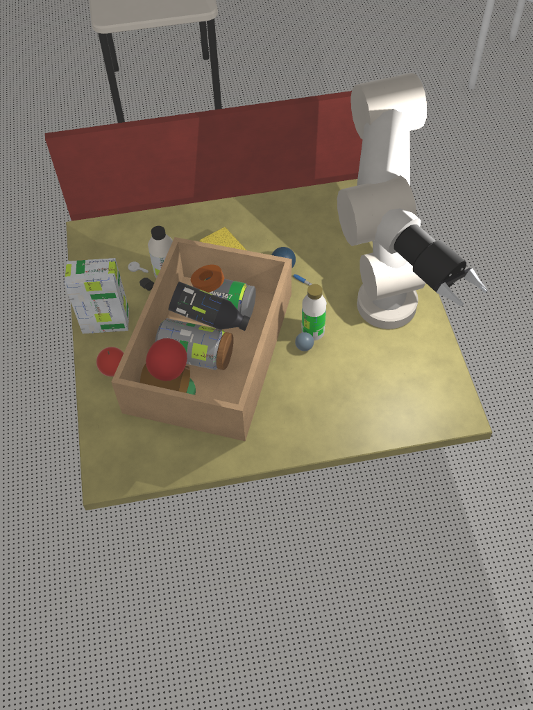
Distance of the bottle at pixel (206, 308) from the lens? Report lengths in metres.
1.6
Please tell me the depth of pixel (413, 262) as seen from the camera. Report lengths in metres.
1.33
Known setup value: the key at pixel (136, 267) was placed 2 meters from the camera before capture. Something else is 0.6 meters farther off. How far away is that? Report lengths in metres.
2.6
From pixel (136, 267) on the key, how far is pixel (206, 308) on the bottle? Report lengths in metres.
0.34
